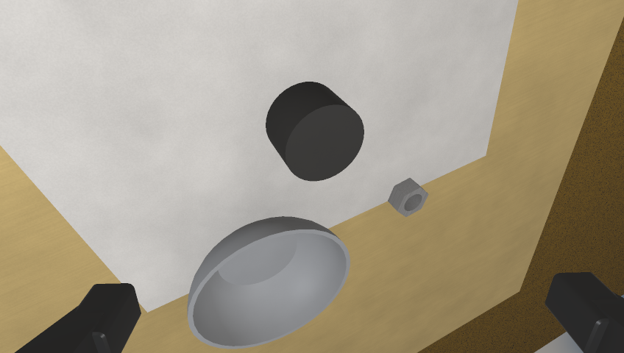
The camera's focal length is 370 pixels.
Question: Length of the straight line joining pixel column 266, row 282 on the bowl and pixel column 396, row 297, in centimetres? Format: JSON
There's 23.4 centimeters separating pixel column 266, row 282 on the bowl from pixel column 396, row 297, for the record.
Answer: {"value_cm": 23.4}

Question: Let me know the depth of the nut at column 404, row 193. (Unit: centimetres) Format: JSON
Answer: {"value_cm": 36.2}

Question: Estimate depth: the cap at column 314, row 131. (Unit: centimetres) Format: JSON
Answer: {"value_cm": 24.1}

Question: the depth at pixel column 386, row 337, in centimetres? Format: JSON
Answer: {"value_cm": 58.4}

